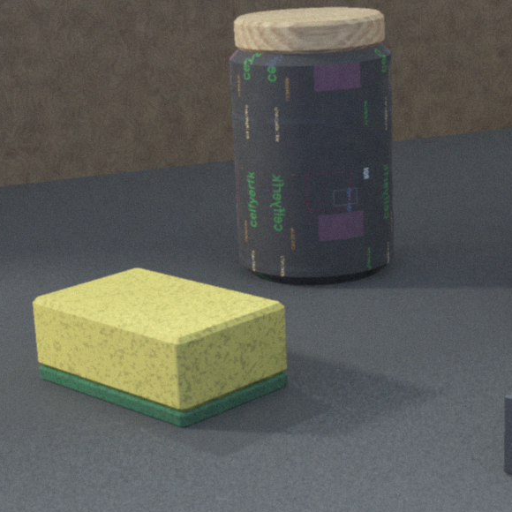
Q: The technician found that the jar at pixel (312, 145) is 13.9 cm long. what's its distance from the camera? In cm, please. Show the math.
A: True span = 13.9 cm (as stated)
Endpoints: (309, 8), (313, 284)
Span in pixels = √((313 − 309)² + (284 − 8)²) = 276 px
Focal length ≈ 1380 px
Depth = focal length × true span / span in pixels = 1380 × 13.9 / 276 = 69.5 cm
